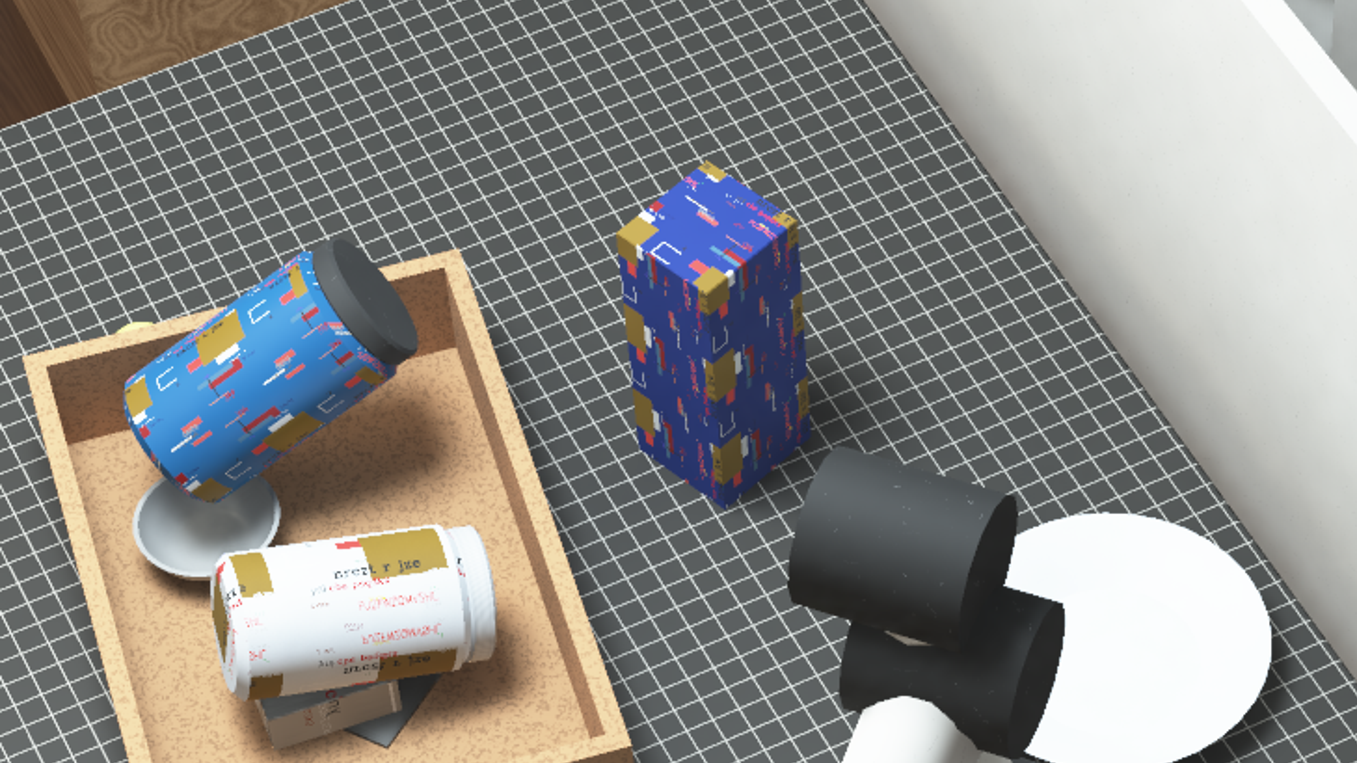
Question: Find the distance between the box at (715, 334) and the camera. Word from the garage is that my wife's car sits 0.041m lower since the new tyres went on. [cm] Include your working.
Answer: Physical span ≈ 10.1 cm
Edge pixels: (627, 344), (803, 325)
Span in the image = √((803 - 627)² + (344 - 325)²) = 177 px
Focal length ≈ 4750 px
Depth = focal length × physical span / span in the image = 4750 × 10.1 / 177 = 271.0 cm
